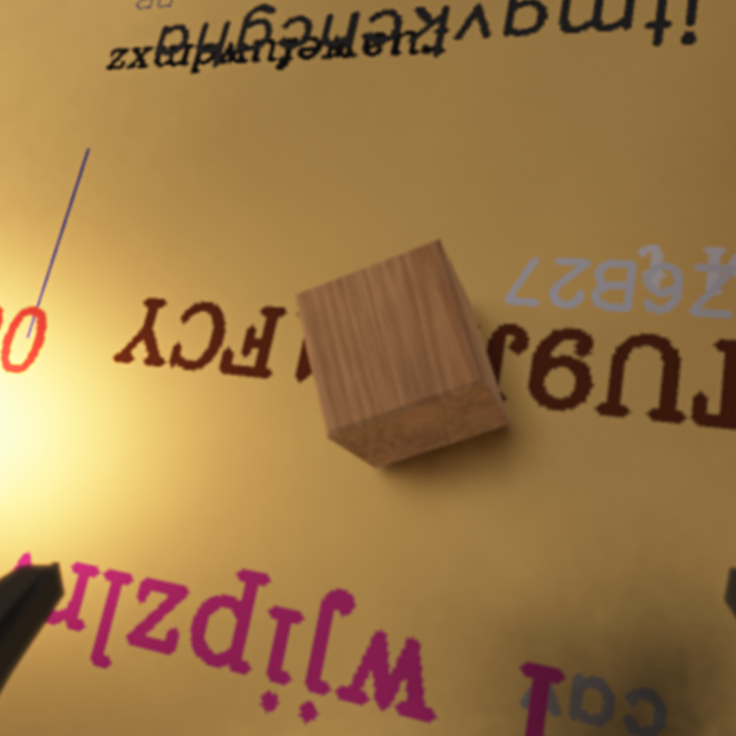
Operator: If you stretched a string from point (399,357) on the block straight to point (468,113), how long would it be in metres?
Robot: 0.102 metres
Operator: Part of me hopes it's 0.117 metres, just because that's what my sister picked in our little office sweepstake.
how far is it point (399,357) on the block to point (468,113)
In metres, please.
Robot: 0.102 metres
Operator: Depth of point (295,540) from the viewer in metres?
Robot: 0.212 metres
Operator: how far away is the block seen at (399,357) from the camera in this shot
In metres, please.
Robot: 0.177 metres
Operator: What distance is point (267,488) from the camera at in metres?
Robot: 0.22 metres
